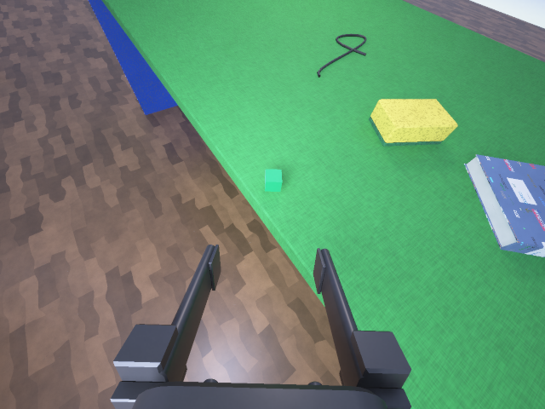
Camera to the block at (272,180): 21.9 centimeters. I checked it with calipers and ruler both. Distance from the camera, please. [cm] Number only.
21.9

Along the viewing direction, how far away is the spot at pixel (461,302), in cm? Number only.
18.6

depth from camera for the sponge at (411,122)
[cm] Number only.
26.4

